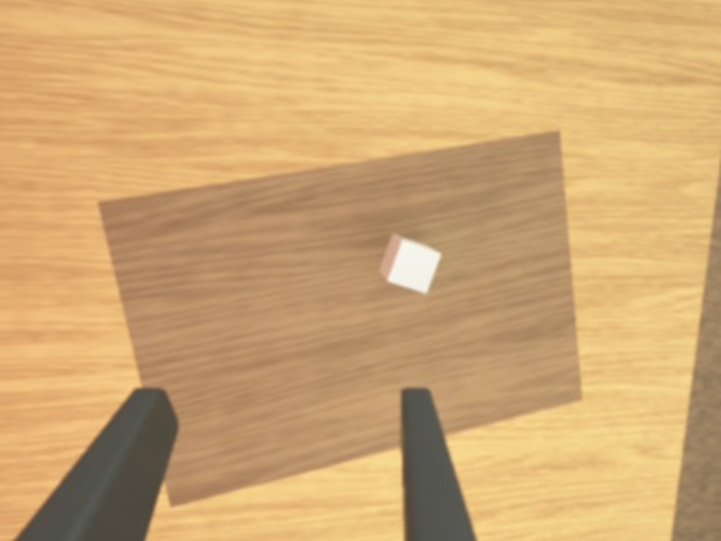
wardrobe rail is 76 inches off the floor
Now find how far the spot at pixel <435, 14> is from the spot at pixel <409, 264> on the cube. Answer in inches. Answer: 7.6
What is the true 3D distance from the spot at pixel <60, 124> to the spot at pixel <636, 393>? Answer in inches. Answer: 21
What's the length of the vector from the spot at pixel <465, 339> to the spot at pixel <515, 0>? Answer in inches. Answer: 11.1
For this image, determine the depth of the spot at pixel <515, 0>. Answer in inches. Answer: 14.7
